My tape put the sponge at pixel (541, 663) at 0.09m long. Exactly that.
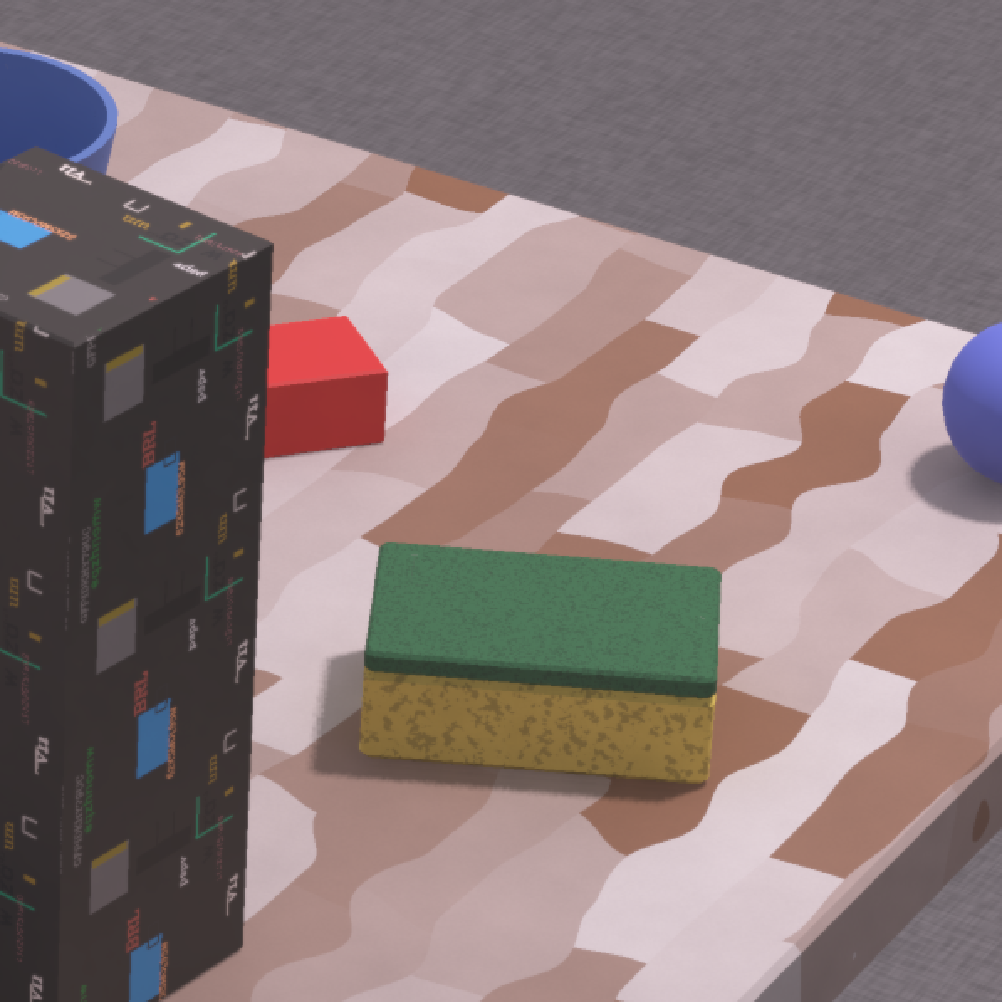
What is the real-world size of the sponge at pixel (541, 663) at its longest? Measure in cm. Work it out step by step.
Actual span ≈ 9.0 cm, as given
Answer: 9.0 cm
